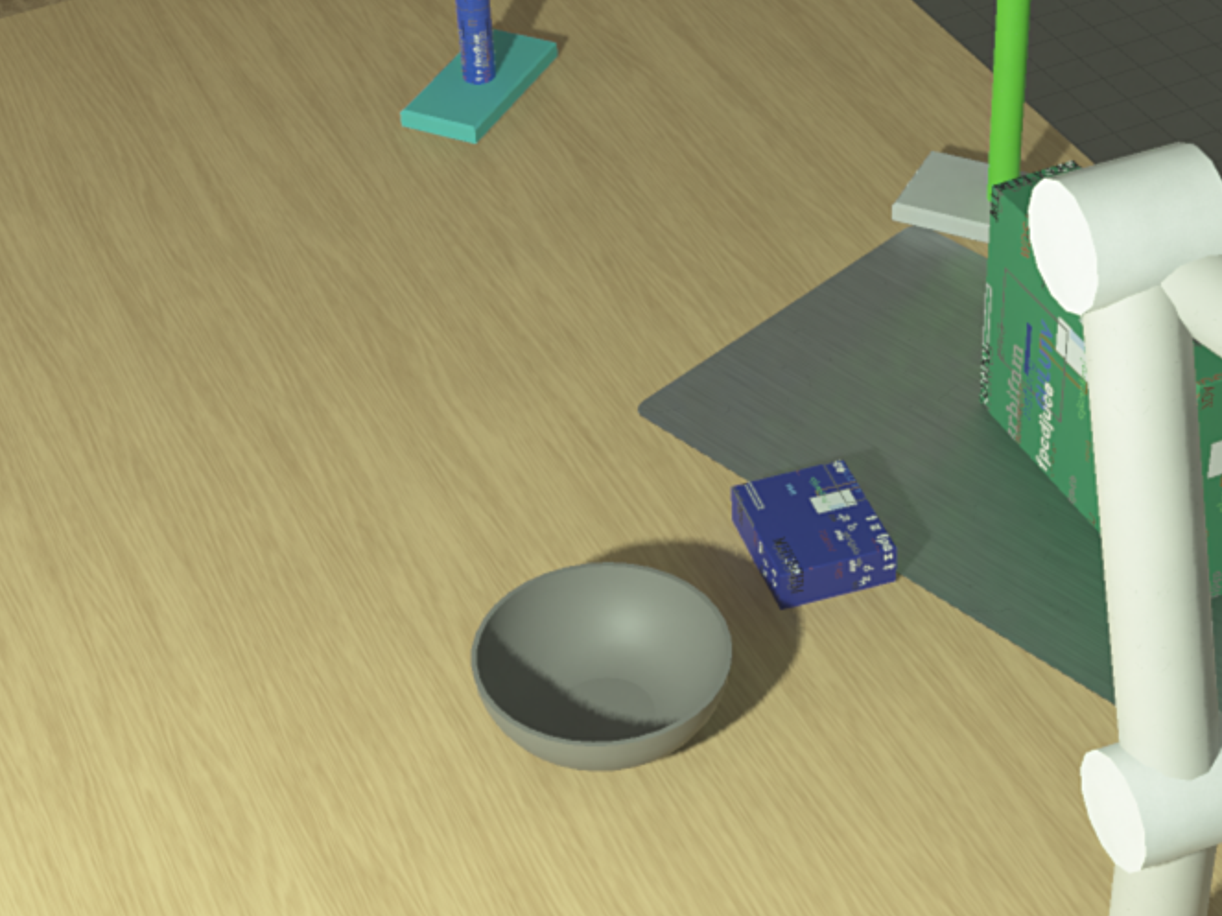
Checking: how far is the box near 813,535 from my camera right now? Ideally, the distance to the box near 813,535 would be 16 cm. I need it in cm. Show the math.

Physical span ≈ 7.5 cm
Edges: (749, 550), (876, 517)
Span in the image = sqrt((876 - 749)^2 + (550 - 517)^2) = 131 px
Focal length ≈ 2680 px
Depth = focal length * physical span / span in the image = 2680 * 7.5 / 131 = 153.4 cm
